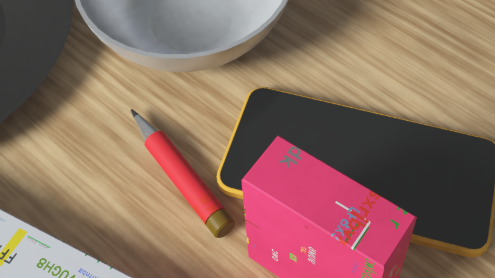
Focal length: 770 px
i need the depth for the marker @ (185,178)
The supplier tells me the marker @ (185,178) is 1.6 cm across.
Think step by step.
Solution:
True size = 1.6 cm (your figure)
Endpoints: (170, 179), (189, 163)
Apparent size = √((189 - 170)² + (179 - 163)²) = 25 px
Depth = focal length · true size / apparent size = 770 · 1.6 / 25 = 49.3 cm
